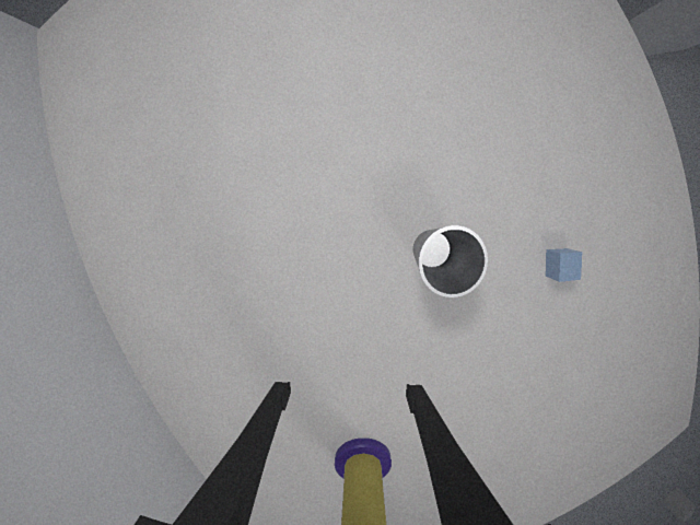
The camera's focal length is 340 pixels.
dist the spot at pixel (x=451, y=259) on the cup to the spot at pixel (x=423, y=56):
27.1 cm
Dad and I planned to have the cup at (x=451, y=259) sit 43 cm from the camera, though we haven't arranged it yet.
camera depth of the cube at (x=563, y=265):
38.9 cm
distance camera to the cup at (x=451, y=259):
41.1 cm
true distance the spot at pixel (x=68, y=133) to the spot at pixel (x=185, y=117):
24.7 cm
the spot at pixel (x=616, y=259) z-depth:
42.4 cm
